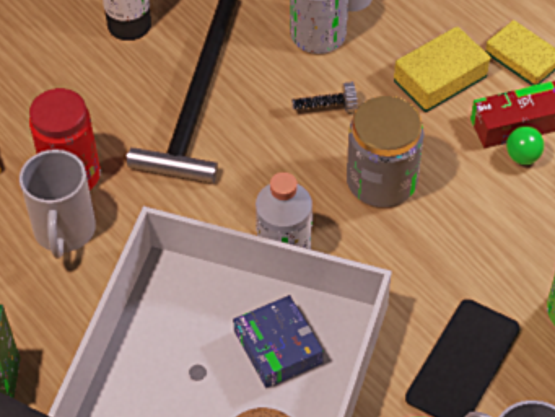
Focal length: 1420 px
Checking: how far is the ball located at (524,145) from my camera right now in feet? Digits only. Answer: 5.7
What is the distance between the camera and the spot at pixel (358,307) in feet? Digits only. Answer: 5.5
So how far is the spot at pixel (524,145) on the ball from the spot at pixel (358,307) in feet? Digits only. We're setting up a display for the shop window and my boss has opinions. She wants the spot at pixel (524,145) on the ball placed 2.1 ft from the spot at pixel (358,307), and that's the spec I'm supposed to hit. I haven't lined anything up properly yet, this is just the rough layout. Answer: 1
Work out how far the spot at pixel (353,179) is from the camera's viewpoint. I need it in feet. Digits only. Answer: 5.7
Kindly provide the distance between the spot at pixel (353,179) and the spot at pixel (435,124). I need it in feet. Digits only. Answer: 0.5
